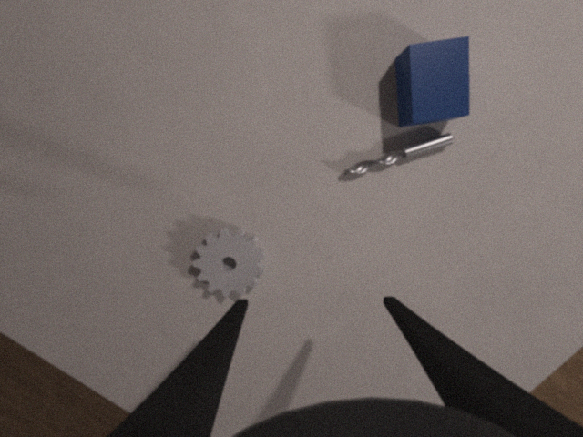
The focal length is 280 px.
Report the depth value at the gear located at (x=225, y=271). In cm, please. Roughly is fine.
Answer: 21 cm
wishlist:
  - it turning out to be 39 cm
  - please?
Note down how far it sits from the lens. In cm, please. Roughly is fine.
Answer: 21 cm
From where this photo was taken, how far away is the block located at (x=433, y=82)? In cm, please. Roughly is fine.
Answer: 17 cm
